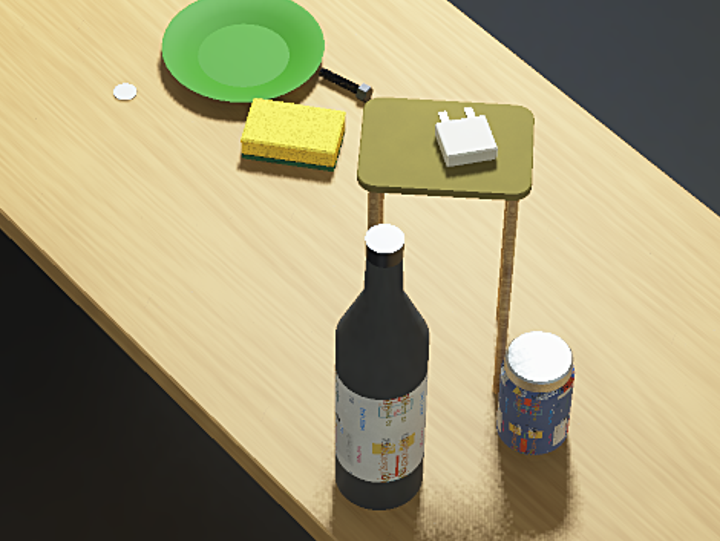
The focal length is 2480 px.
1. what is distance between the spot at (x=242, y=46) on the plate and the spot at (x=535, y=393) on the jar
~58 cm
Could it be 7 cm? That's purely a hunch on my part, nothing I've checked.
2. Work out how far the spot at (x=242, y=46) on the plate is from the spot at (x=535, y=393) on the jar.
~58 cm
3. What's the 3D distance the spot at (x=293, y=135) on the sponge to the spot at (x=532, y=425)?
~42 cm
